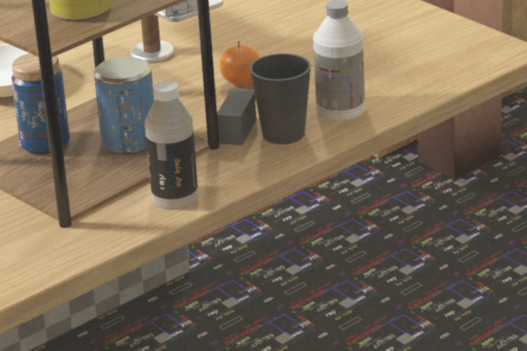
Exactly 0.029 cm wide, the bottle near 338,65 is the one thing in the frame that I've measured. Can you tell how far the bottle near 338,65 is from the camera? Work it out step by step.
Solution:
0.029 cm can't be right, so I'll go by the picture.
Real size ~ 6.7 cm
Opposite edges: (314, 61), (363, 59)
Size in pixels = sqrt((363 - 314)**2 + (61 - 59)**2) = 49 px
Focal length ~ 1520 px
Depth = focal length * real size / size in pixels = 1520 * 6.7 / 49 = 207.8 cm
